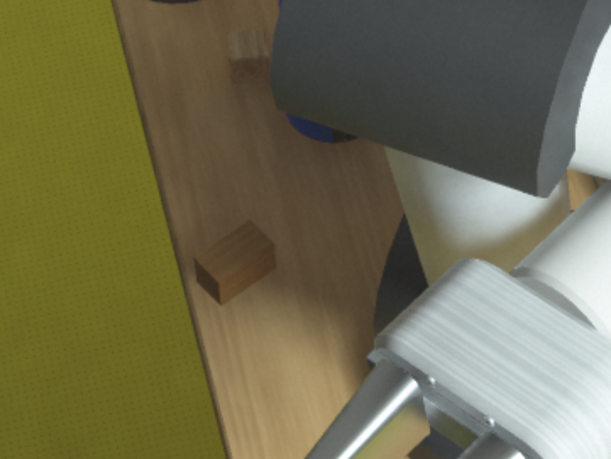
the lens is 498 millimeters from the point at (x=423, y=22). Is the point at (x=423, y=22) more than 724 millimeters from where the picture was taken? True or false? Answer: False.
